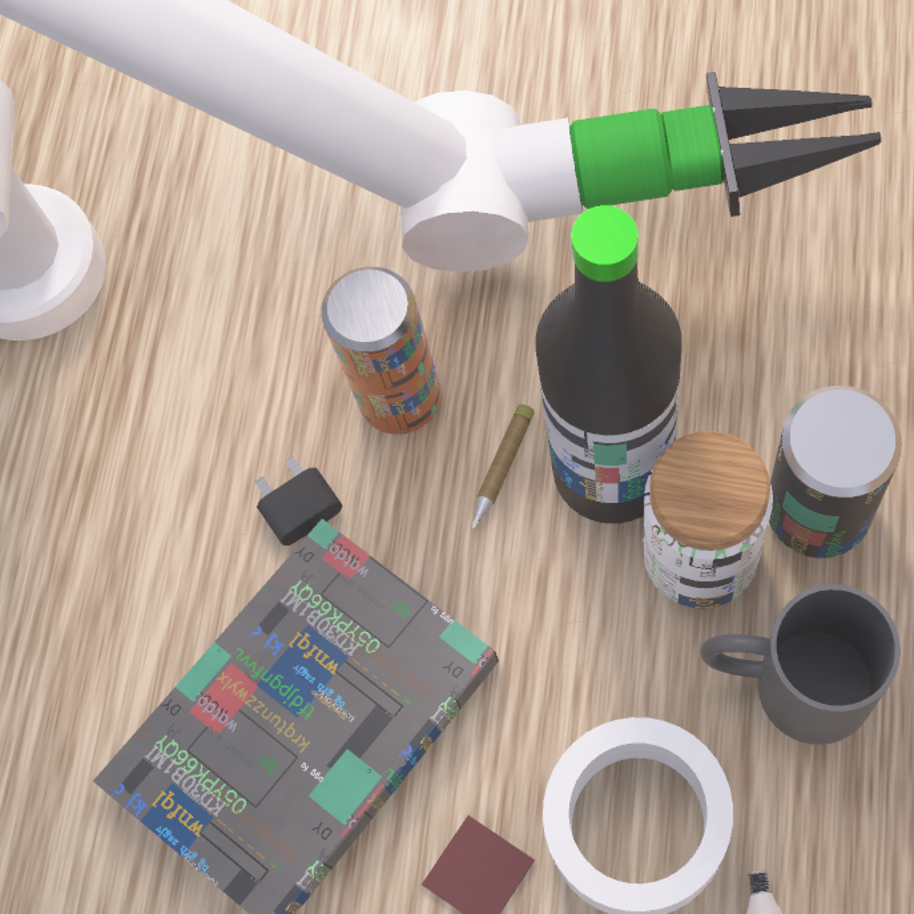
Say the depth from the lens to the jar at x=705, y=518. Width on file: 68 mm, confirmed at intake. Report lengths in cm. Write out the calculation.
Real size = 6.8 cm (your figure)
Edges: (644, 519), (768, 519)
Size in the image = 768 - 644 = 124 px
Focal length ≈ 1580 px
Depth = focal length × real size / size in the image = 1580 × 6.8 / 124 = 86.6 cm
